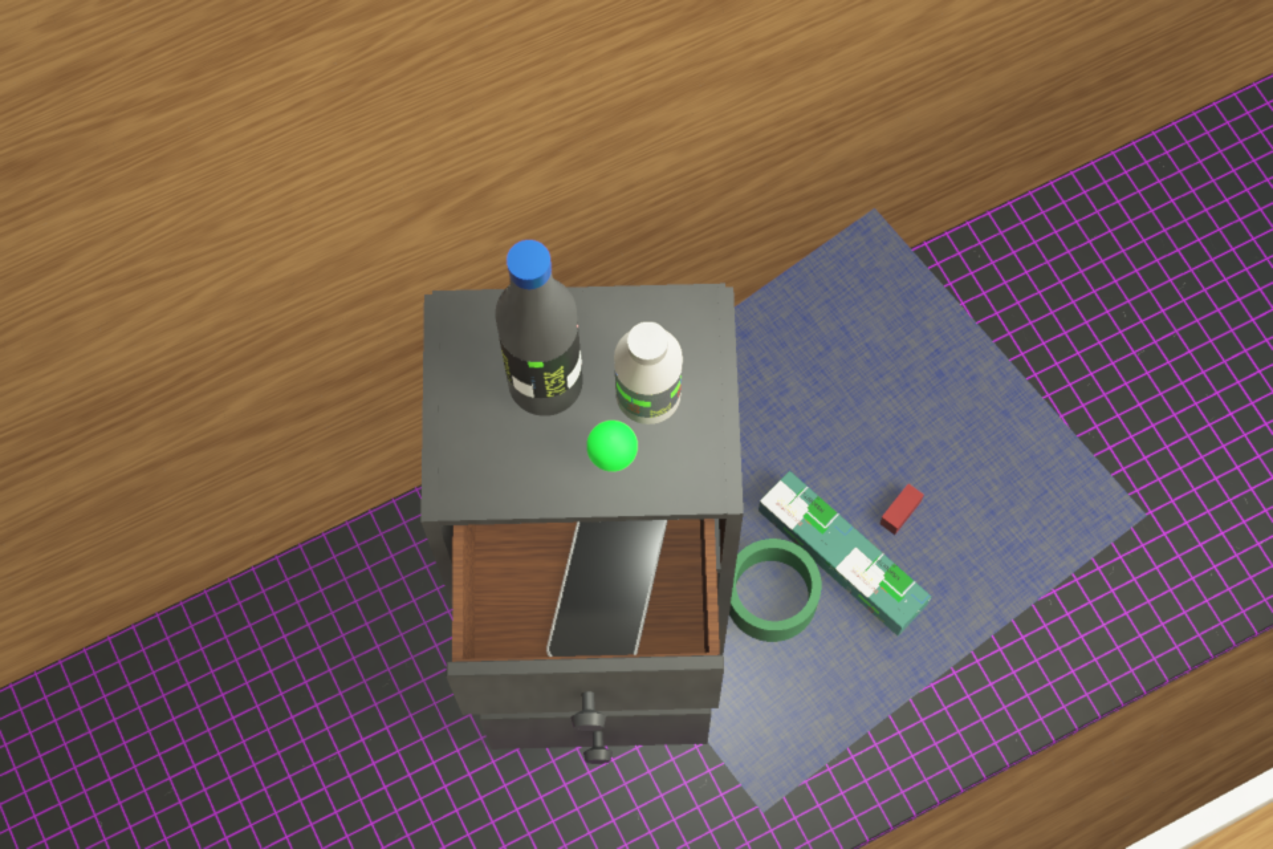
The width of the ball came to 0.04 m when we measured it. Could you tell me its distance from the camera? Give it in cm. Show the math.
True size = 4.0 cm (as stated)
Edges: (594, 463), (629, 428)
Size in pixels = √((629 - 594)² + (463 - 428)²) = 49 px
Focal length ≈ 2000 px
Depth = focal length · true size / size in pixels = 2000 · 4.0 / 49 = 163.3 cm
